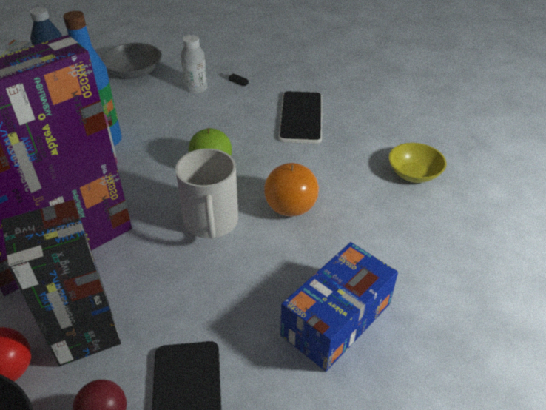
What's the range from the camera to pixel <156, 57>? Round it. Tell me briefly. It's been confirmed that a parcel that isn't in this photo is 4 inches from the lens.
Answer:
The camera is 46 inches from pixel <156, 57>.
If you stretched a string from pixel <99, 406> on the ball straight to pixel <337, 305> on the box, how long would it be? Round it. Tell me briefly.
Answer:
About 11 inches.
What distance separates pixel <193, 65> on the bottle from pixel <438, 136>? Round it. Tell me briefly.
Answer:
I get 19 inches.
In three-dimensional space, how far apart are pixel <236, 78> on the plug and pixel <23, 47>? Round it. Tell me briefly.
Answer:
Approximately 17 inches.
